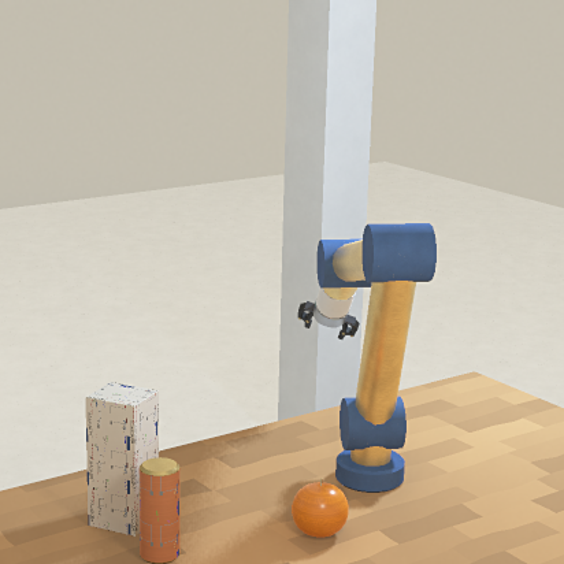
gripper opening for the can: 5 cm
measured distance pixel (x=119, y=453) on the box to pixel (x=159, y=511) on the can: 12 cm
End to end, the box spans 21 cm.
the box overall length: 21 cm
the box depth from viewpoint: 185 cm
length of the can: 14 cm
